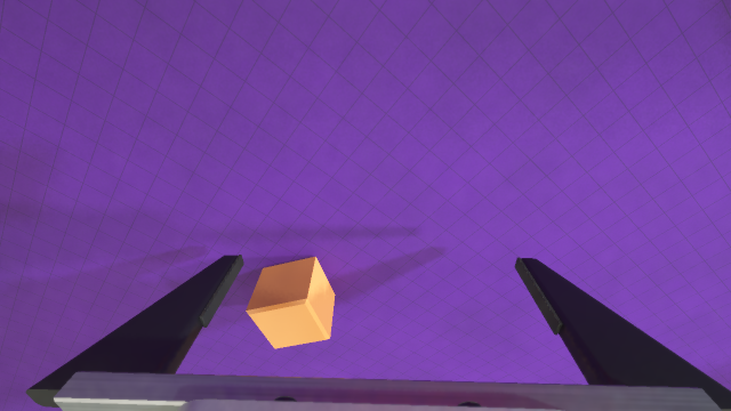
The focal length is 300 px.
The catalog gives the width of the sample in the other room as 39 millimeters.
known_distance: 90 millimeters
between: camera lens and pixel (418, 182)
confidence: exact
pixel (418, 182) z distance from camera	90 millimeters
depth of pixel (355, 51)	71 millimeters
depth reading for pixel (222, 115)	79 millimeters
